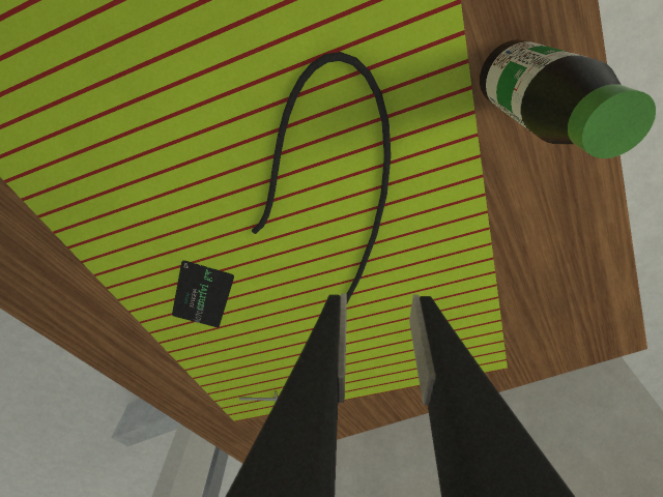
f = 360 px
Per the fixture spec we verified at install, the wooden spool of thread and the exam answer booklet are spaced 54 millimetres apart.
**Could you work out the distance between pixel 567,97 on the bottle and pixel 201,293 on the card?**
358 millimetres

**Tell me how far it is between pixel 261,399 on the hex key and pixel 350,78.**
426 millimetres

